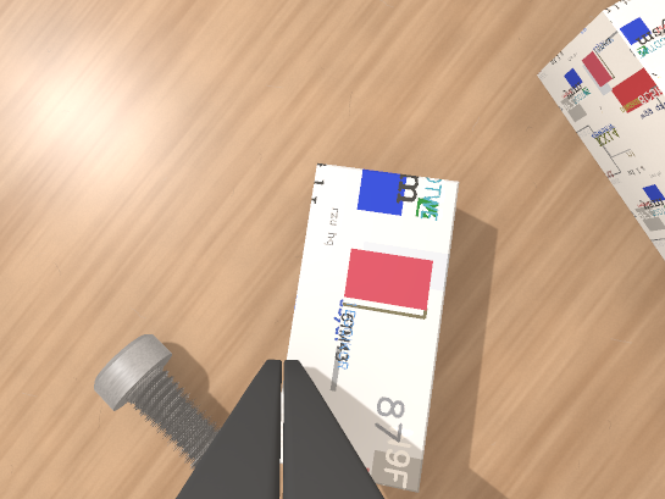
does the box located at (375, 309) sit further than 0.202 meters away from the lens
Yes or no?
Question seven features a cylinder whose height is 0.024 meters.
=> No
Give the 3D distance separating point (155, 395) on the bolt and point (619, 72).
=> 0.205 meters
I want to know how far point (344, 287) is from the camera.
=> 0.171 meters
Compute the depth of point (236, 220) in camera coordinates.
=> 0.207 meters
